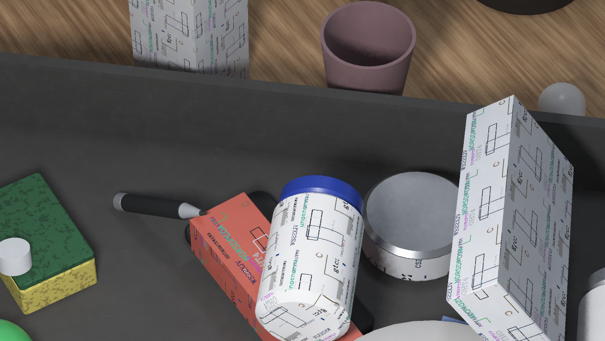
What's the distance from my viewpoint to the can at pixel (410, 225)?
I'd estimate 4.6 feet.
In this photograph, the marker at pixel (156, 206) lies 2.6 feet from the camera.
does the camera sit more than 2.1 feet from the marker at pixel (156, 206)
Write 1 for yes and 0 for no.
1
